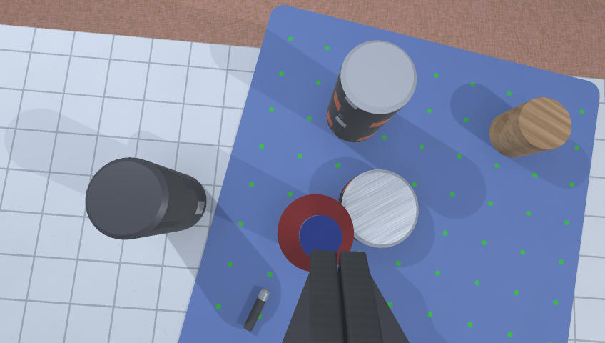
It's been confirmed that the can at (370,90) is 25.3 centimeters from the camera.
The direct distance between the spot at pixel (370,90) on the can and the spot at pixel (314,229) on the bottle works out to 12 centimeters.
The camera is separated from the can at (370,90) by 25.3 centimeters.
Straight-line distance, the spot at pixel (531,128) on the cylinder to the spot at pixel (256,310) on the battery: 33.7 centimeters.
